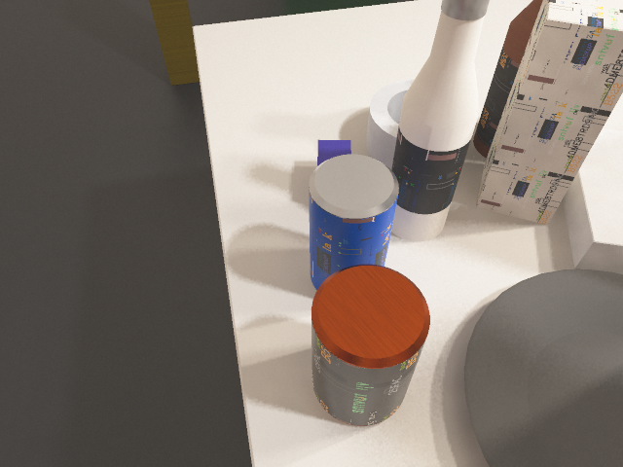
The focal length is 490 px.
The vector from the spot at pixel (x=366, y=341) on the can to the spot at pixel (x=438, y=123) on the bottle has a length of 17.8 centimetres.
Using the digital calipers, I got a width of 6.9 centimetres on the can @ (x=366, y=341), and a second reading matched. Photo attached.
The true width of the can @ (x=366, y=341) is 6.9 centimetres.
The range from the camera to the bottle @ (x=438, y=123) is 36.8 centimetres.
